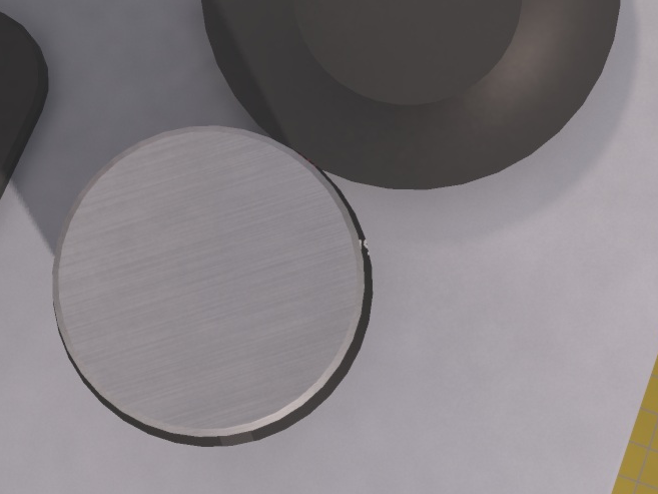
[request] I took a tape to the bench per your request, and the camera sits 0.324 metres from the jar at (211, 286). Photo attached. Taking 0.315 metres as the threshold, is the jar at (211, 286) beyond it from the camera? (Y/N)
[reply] Y
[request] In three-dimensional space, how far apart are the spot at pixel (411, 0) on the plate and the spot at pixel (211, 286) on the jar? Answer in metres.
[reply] 0.184
